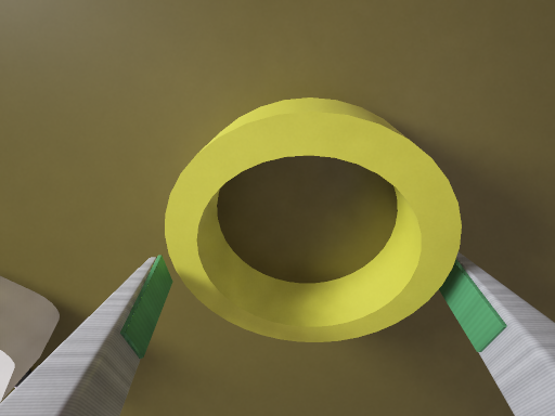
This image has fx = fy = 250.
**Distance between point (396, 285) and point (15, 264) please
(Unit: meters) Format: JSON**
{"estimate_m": 0.196}

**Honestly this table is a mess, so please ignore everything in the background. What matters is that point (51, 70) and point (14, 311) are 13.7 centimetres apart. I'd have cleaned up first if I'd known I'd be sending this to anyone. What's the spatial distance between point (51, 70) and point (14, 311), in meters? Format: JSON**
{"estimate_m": 0.137}

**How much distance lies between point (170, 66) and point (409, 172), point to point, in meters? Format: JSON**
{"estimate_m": 0.08}

